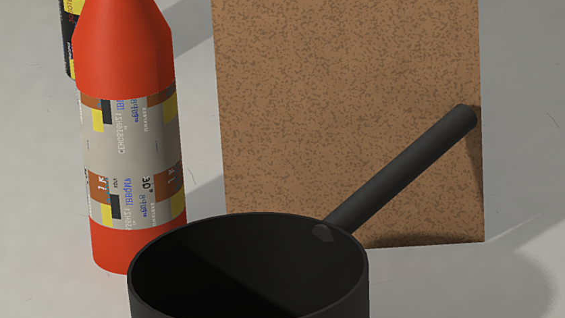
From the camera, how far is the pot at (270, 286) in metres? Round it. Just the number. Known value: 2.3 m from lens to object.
2.3

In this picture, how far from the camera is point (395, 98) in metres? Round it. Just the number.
2.4

